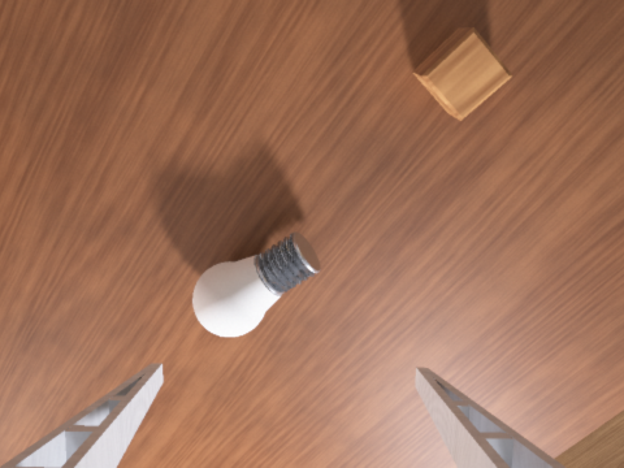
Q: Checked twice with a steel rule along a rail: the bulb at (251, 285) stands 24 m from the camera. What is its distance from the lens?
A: About 23.5 cm, going by the photo. Is 24 m a typo?
